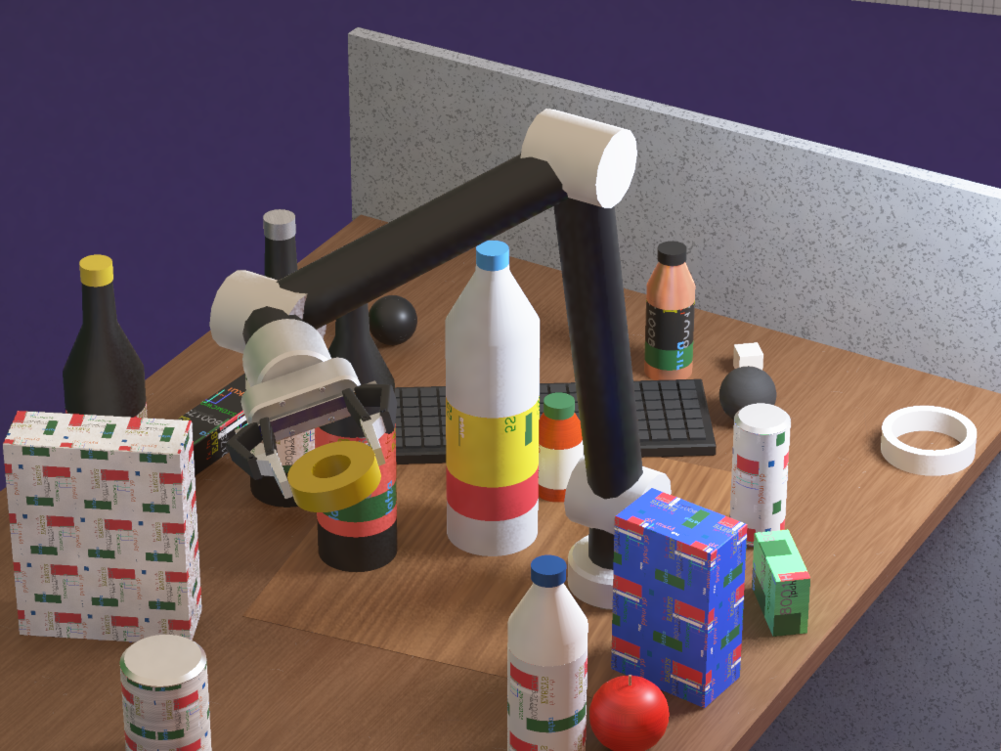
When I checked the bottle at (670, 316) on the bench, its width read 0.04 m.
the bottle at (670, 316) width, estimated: 0.04 m.
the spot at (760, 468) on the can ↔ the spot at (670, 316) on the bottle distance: 0.26 m.
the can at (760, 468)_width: 0.04 m.
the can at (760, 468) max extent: 0.1 m.
